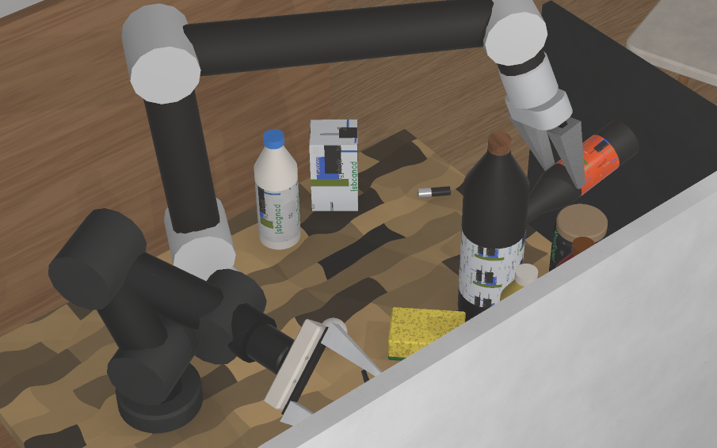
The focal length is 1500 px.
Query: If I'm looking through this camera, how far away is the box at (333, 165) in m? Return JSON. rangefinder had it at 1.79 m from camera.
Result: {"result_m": 1.79}
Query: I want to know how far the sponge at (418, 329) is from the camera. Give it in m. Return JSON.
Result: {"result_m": 1.65}
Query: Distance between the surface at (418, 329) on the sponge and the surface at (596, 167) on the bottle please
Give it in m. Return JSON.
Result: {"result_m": 0.28}
